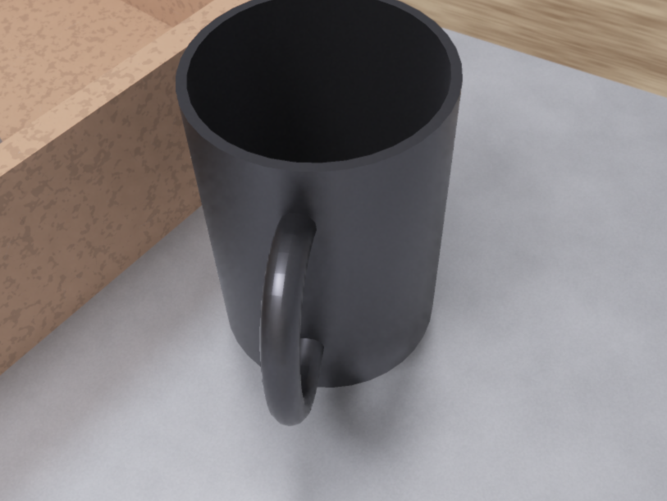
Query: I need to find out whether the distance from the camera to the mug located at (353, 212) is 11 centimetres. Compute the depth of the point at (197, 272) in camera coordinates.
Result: 30 centimetres
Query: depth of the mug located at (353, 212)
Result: 19.8 centimetres
